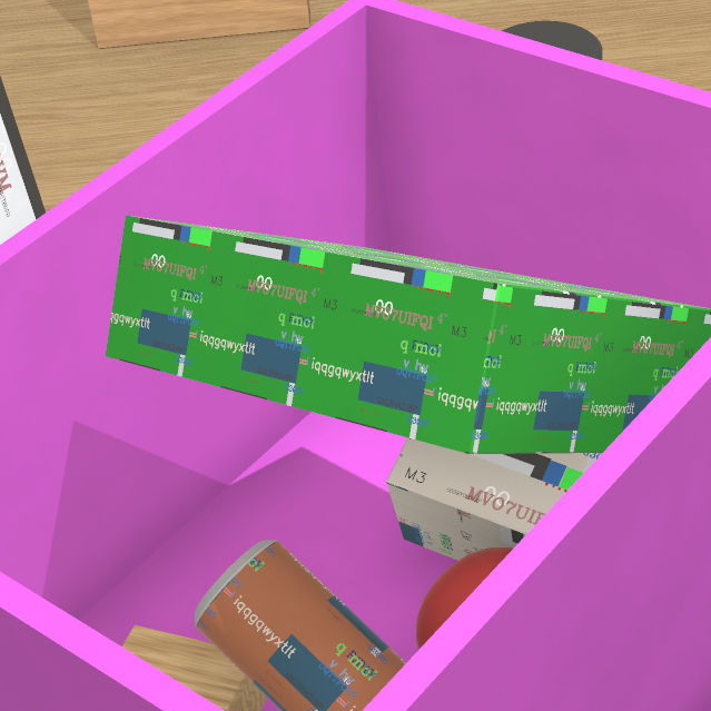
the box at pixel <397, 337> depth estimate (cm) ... 62.6
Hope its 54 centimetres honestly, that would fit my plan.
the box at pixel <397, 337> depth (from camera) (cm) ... 62.6
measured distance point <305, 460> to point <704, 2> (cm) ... 227.8
